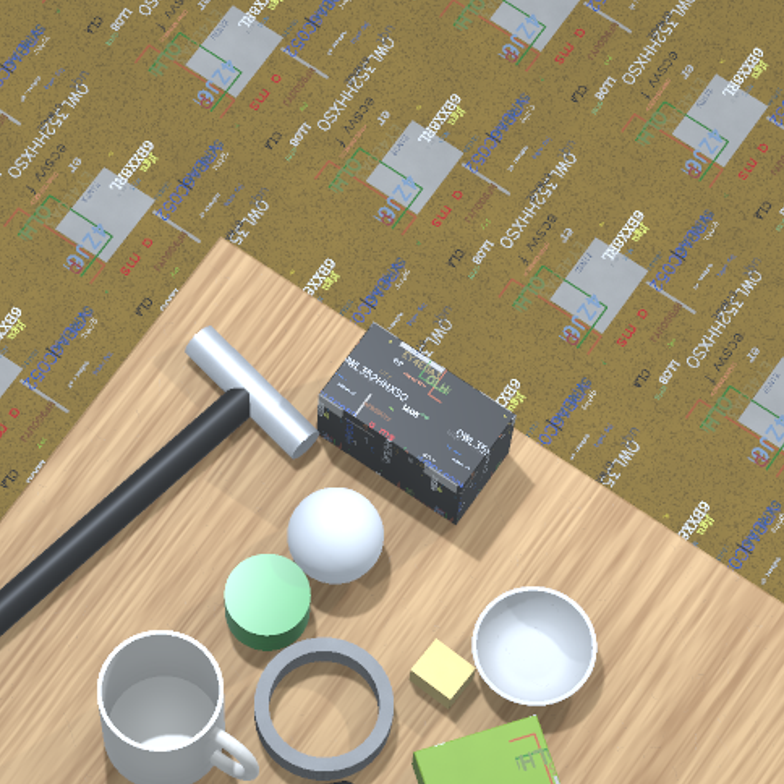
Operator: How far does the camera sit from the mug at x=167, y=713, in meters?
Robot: 2.37 meters
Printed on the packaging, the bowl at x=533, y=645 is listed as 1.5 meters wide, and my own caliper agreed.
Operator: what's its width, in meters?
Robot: 1.5 meters can't be right. It looks like about 0.08 meters.
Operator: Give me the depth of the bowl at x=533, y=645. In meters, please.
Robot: 2.39 meters
